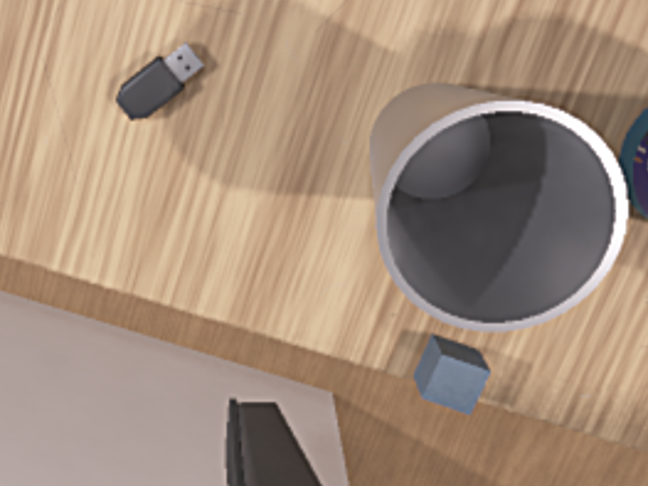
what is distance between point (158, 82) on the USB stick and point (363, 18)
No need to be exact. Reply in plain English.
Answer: Straight-line distance, point (158, 82) on the USB stick to point (363, 18): 9 cm.
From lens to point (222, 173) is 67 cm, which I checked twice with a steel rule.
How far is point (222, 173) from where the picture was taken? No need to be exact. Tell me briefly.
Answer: The range from the camera to point (222, 173) is 67 cm.
